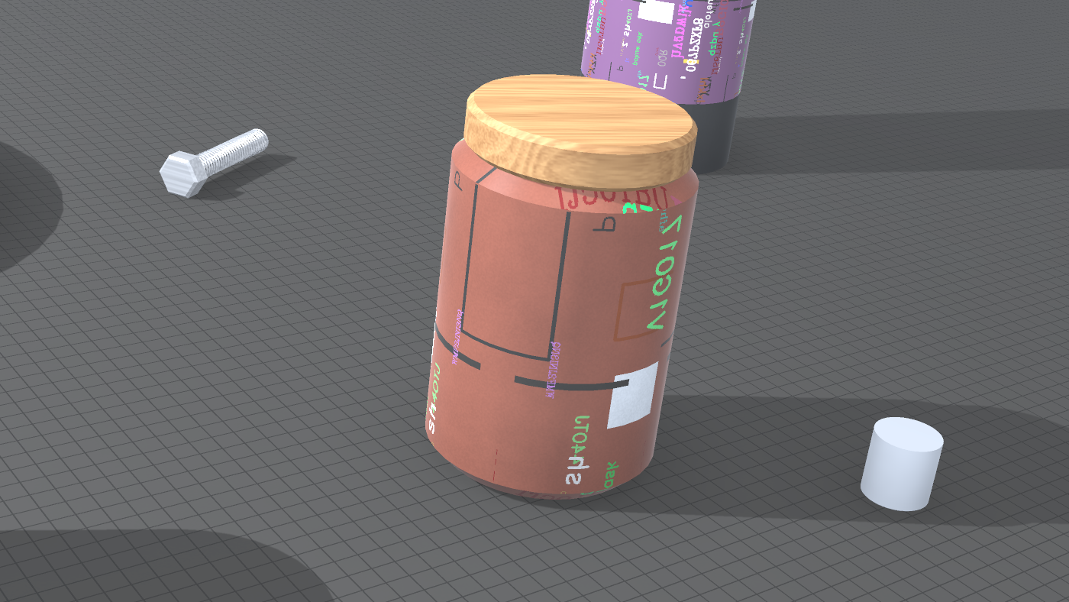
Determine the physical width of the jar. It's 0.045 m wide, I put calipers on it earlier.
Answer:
0.045 m
